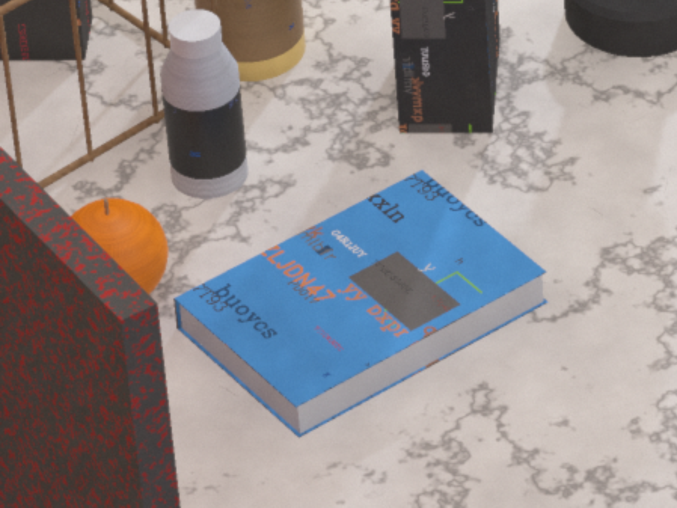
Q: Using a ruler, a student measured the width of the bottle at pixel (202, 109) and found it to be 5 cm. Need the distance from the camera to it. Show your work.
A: Physical span ≈ 5.0 cm (given)
Opposite edges: (163, 108), (240, 100)
Apparent span = √((240 − 163)² + (108 − 100)²) = 77 px
Focal length ≈ 5030 px
Depth = focal length × physical span / apparent span = 5030 × 5.0 / 77 = 326.6 cm
